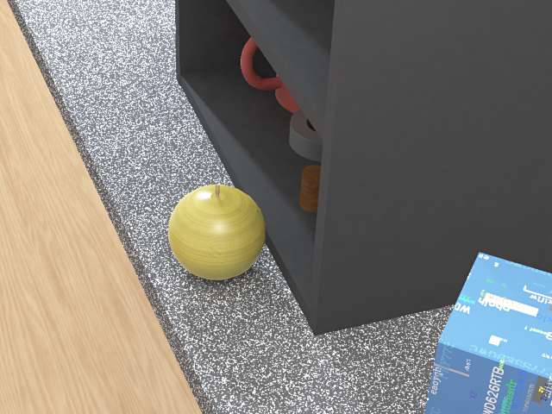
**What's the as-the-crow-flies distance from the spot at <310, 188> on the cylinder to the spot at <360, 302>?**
11.7 centimeters

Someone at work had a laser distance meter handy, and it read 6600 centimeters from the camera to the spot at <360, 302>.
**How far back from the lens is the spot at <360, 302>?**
6600 centimeters can't be right. It looks like about 71.3 centimeters.

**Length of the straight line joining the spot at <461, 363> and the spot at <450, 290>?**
29.2 centimeters

